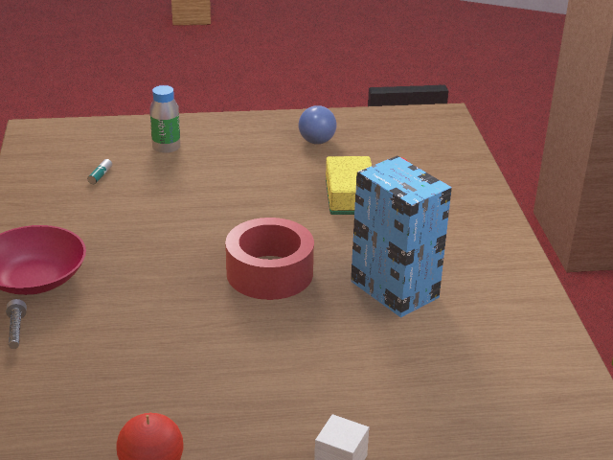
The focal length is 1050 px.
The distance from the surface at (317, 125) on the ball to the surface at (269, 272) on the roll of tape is 37.5 centimetres.
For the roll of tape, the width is 10.4 centimetres.
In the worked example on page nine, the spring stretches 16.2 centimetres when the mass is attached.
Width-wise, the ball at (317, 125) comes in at 5.4 centimetres.
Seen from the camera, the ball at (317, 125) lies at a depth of 155.1 centimetres.
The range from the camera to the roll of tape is 124.3 centimetres.
